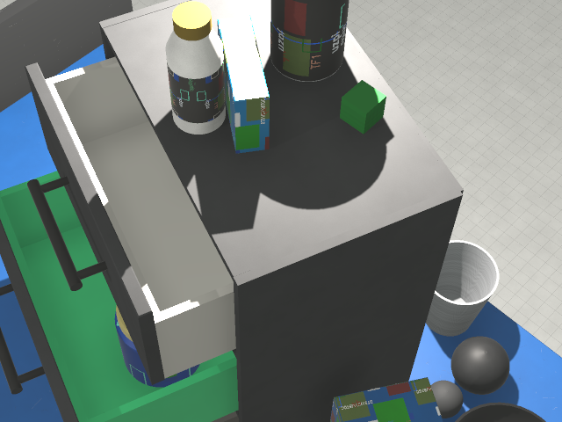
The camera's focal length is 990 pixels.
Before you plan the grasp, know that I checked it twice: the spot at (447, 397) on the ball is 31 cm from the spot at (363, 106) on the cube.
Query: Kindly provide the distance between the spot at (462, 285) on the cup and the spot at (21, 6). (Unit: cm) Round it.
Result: ~49 cm
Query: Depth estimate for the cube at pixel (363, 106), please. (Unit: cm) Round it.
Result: ~61 cm
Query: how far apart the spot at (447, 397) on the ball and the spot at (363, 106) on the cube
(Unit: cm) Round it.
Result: 31 cm
